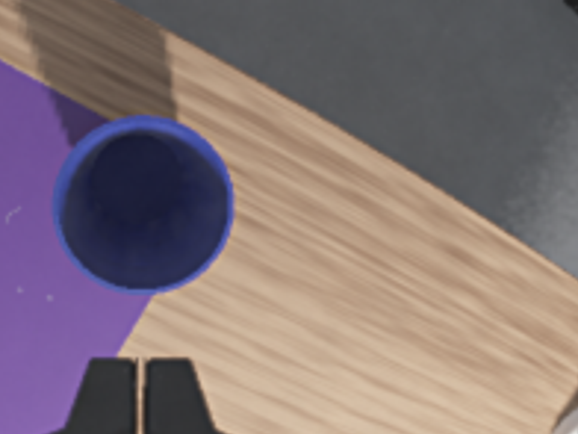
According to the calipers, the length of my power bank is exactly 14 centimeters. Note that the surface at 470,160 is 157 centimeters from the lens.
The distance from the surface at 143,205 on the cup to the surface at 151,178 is 1.9 centimeters.
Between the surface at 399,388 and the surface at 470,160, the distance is 113.1 centimeters.
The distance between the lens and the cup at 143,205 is 43.7 centimeters.
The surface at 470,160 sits 157 centimeters from the camera.
